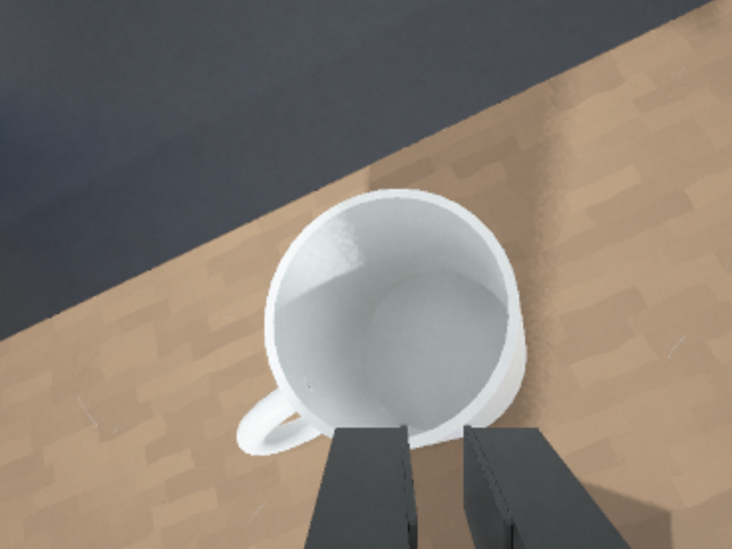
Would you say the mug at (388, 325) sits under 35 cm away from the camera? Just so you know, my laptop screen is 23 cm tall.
Yes
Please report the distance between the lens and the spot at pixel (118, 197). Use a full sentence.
The spot at pixel (118, 197) has a depth from the camera of 119 cm.
